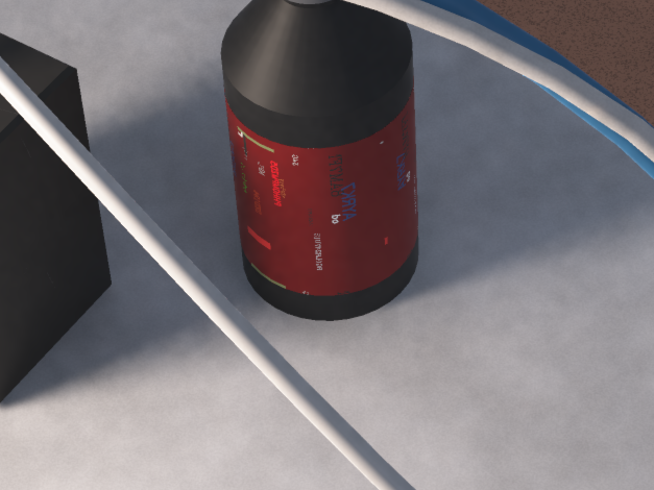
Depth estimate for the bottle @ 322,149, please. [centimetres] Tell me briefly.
94.3 cm.
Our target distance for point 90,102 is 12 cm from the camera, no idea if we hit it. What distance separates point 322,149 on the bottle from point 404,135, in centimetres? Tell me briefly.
Close to 3.6 cm.
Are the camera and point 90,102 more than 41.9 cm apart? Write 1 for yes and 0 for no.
1
